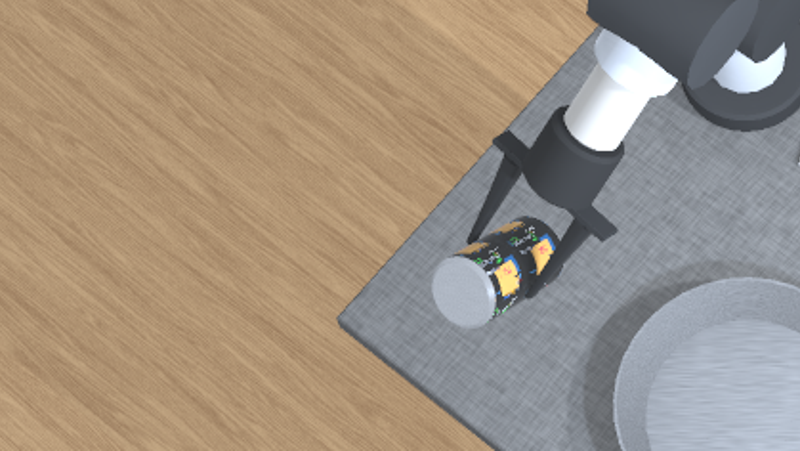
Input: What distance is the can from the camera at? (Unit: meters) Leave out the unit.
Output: 3.03
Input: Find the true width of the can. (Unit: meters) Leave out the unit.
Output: 0.06
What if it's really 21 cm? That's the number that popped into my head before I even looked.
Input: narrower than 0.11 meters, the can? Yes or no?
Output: yes
